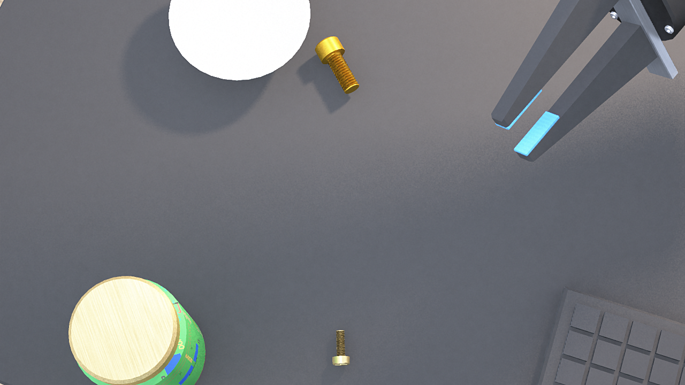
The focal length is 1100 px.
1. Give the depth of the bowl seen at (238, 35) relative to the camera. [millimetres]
794 millimetres
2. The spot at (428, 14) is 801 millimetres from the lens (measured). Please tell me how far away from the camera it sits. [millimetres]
801 millimetres
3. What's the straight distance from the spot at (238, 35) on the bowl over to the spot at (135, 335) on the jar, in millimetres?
260 millimetres
